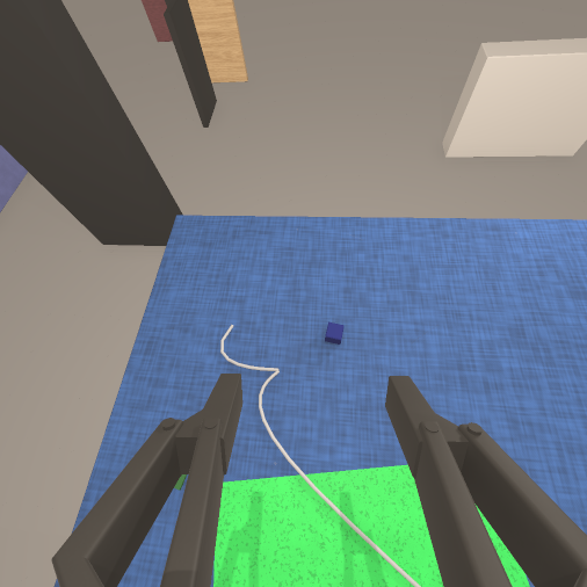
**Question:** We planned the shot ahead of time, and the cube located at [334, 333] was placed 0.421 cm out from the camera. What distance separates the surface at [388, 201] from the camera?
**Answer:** 1.714 m.

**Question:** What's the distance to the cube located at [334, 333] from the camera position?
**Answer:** About 0.421 m, going by the photo. Is 0.421 cm a typo?

